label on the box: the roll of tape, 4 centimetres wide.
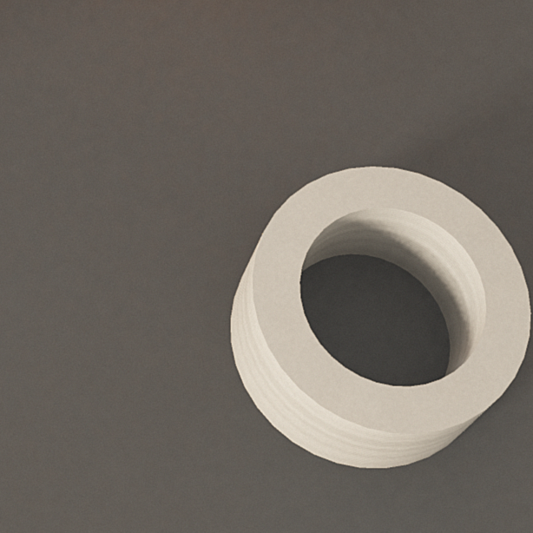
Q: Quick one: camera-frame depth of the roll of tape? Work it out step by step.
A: Real size = 4.0 cm (as stated)
Edges: (269, 421), (481, 210)
Size in the image = √((481 - 269)² + (421 - 210)²) = 299 px
Focal length ≈ 1450 px
Distance from the camera = focal length × real size / size in the image = 1450 × 4.0 / 299 = 19.4 cm
